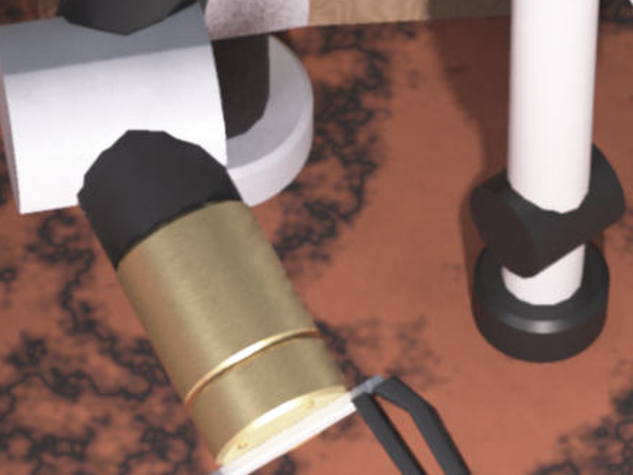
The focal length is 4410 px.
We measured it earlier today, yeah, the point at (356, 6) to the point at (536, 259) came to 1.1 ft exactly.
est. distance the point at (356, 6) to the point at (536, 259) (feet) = 1.1
